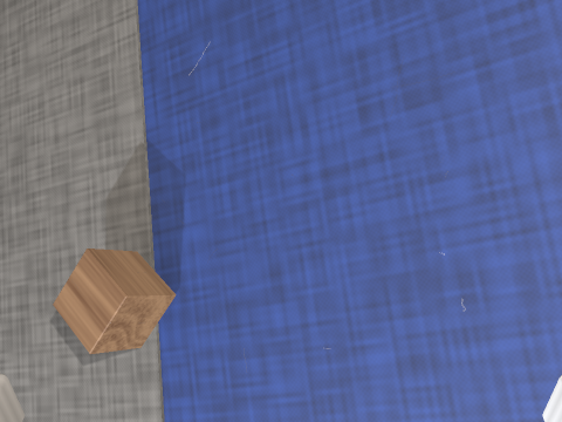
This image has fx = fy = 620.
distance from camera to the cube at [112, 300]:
36 centimetres
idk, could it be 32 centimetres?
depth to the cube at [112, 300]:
36 centimetres
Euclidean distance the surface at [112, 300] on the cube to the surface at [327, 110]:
17 centimetres
